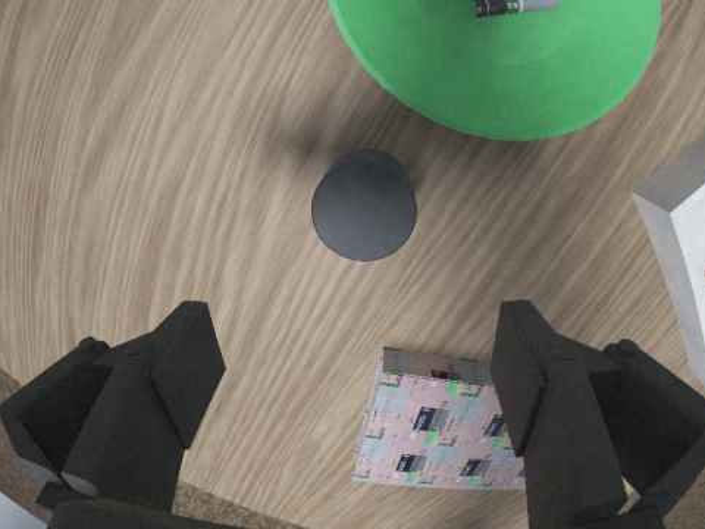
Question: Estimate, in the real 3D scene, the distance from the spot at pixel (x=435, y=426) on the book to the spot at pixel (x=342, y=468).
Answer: About 12 cm

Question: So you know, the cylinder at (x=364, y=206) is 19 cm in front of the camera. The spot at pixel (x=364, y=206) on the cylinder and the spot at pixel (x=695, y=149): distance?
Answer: About 23 cm

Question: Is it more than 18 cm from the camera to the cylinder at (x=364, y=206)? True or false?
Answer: True

